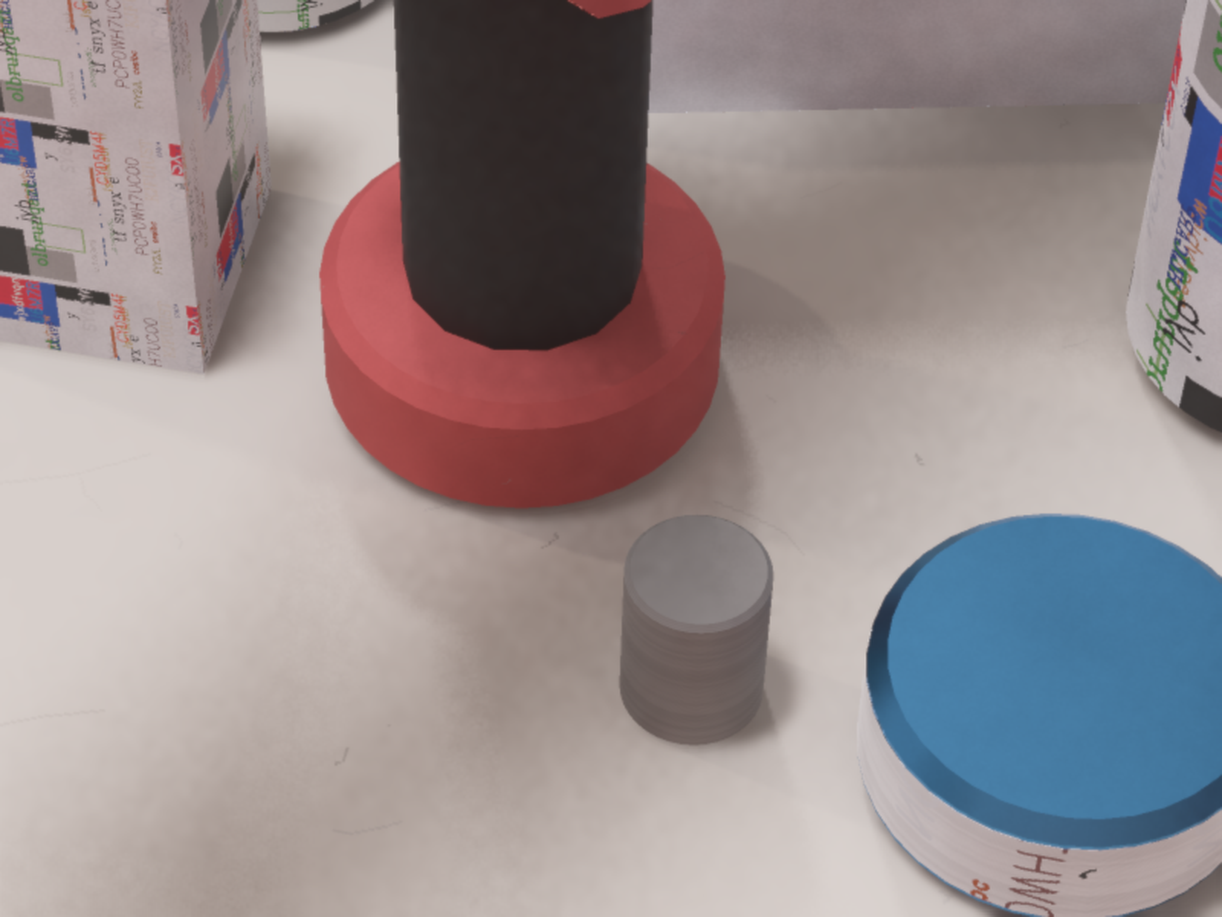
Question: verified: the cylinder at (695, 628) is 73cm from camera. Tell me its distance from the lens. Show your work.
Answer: Depth ≈ 73.0 cm (your figure)
So the depth is 73.0 cm.
